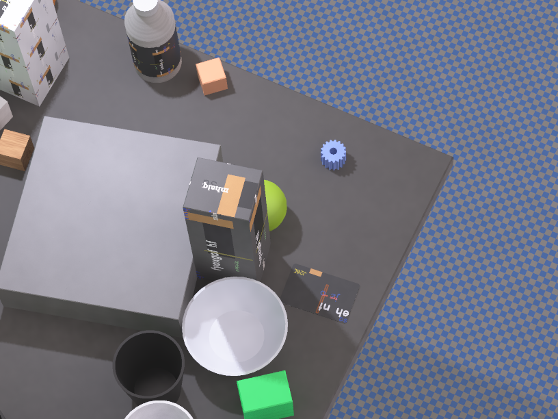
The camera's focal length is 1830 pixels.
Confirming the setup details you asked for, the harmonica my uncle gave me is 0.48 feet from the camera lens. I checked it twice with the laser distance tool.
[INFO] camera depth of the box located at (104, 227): 7.2 feet
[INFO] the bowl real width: 0.4 feet
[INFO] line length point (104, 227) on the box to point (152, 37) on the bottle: 0.8 feet
